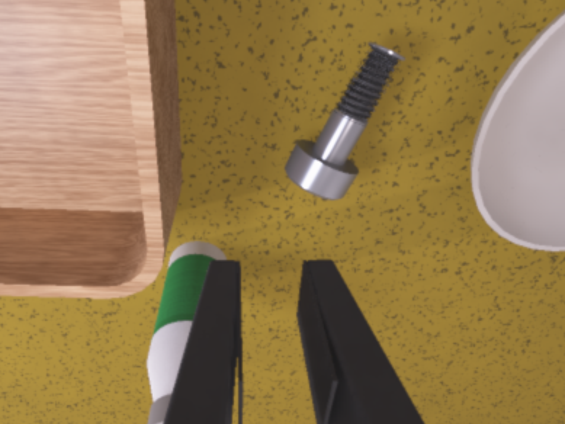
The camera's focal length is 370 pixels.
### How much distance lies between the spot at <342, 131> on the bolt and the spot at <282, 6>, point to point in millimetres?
Looks like 67 millimetres.

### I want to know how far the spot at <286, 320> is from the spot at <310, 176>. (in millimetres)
Close to 148 millimetres.

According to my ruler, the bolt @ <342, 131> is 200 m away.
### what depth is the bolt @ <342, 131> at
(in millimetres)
200 m can't be right. It looks like about 200 millimetres.

